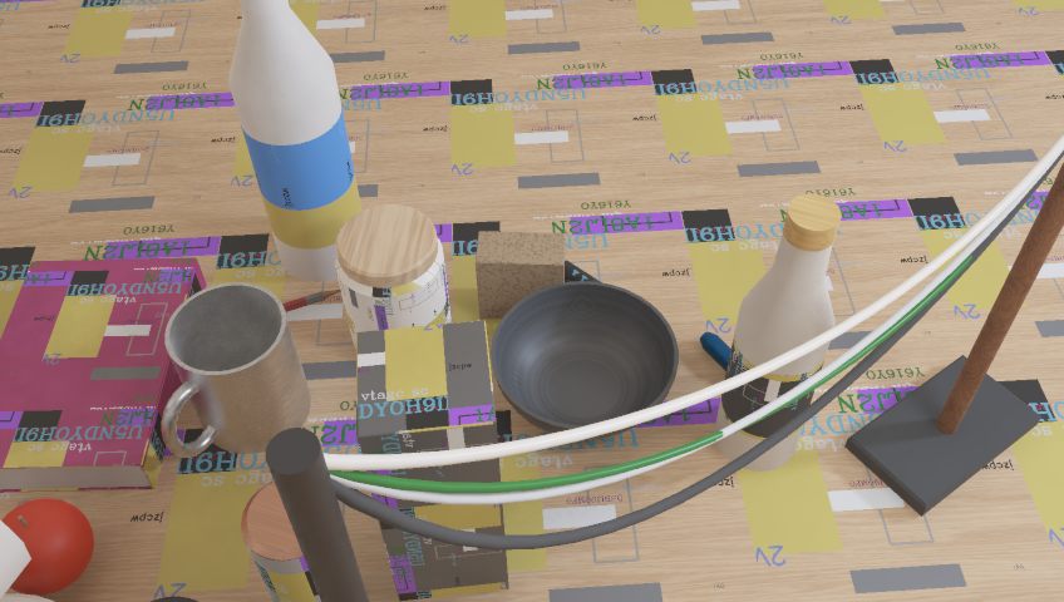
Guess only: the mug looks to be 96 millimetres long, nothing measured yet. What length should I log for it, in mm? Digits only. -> 122
